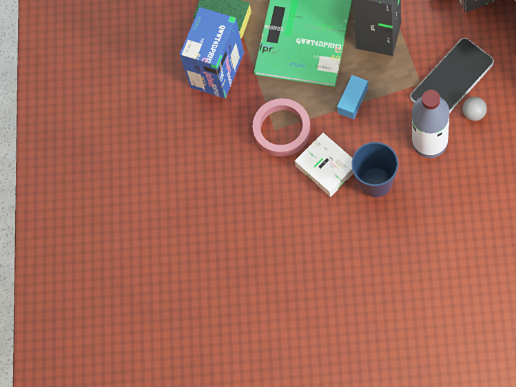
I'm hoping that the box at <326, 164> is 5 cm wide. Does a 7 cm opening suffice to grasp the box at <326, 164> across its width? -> No
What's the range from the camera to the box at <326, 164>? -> 281 cm
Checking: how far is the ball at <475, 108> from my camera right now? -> 284 cm
